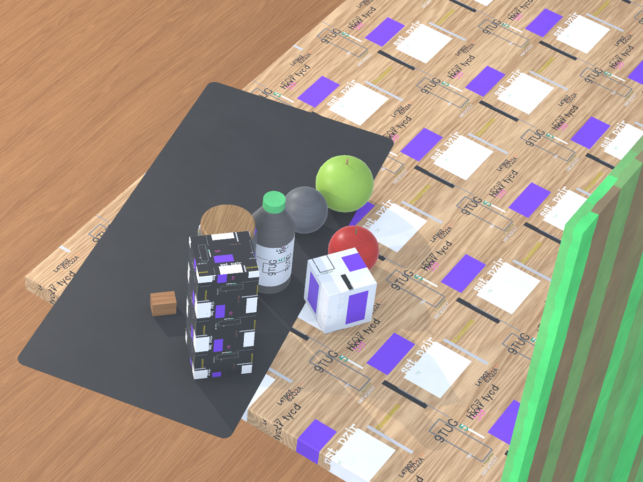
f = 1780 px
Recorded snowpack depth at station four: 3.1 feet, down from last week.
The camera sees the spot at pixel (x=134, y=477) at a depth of 9.7 feet.
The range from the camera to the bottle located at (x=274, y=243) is 7.8 feet.
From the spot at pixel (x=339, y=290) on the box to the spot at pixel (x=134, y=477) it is 2.5 feet.
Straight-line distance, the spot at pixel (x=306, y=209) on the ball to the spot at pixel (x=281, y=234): 0.4 feet.
